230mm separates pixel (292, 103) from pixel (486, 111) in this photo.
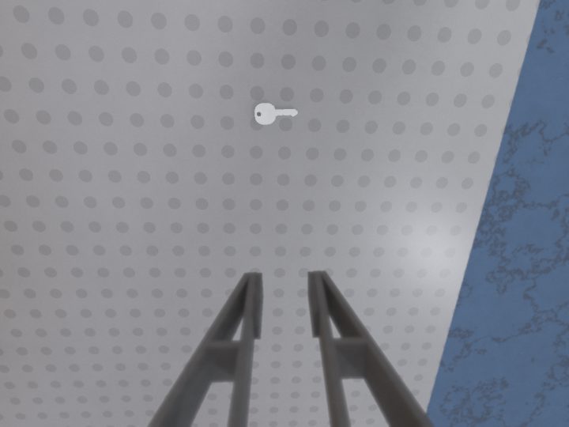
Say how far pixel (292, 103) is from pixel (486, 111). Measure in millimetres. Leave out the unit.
230
